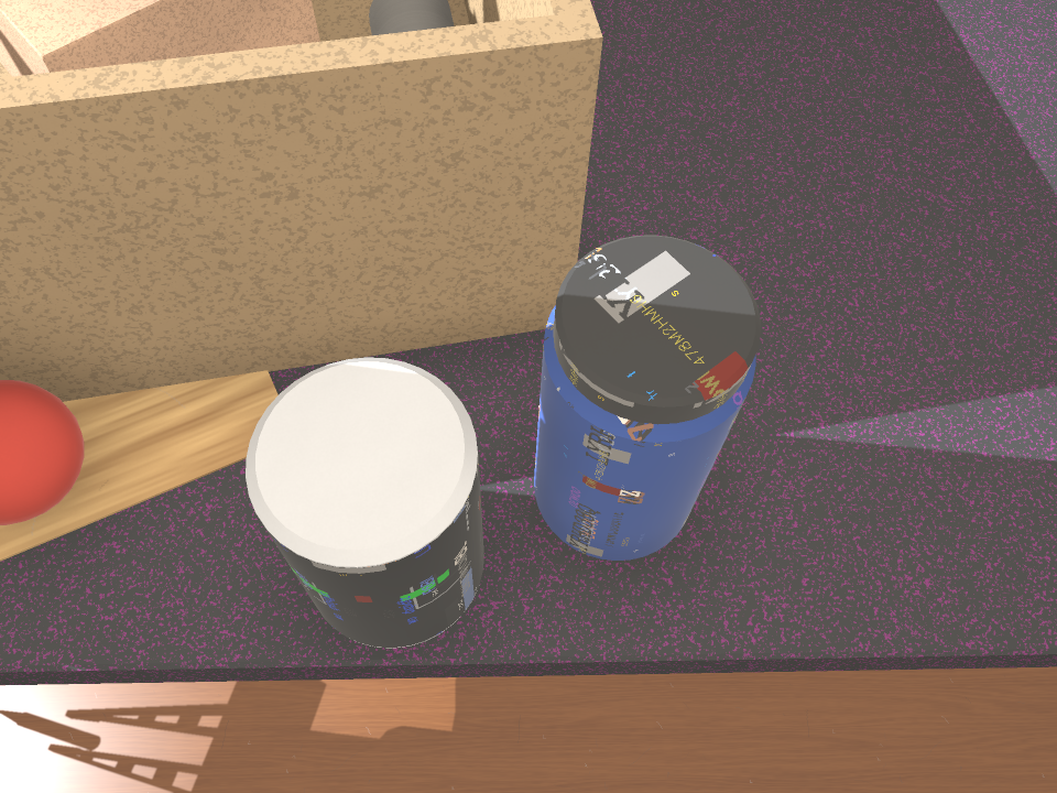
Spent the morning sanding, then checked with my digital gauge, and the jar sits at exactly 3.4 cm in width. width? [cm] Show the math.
Actual size ≈ 3.4 cm (given)
So the width is 3.4 cm.
